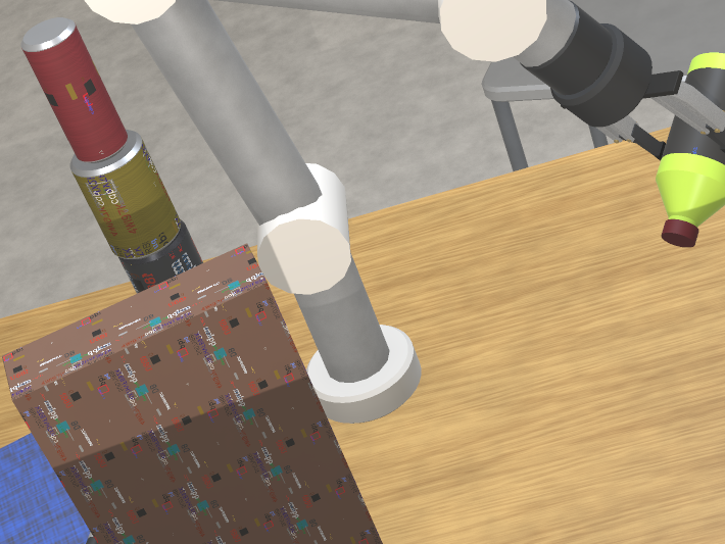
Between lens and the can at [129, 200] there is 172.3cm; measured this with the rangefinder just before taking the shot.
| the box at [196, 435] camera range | 139.4cm. |
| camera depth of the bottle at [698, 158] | 154.9cm. |
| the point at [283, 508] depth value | 146.7cm. |
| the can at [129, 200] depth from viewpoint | 172.3cm. |
